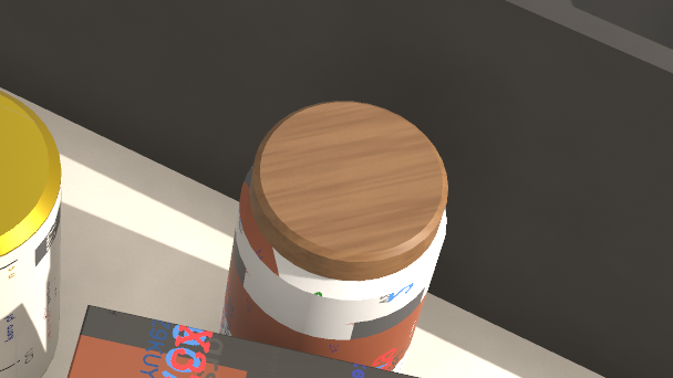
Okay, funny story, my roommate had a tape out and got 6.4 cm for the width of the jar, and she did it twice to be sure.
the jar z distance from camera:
58.4 cm
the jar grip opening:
6.4 cm
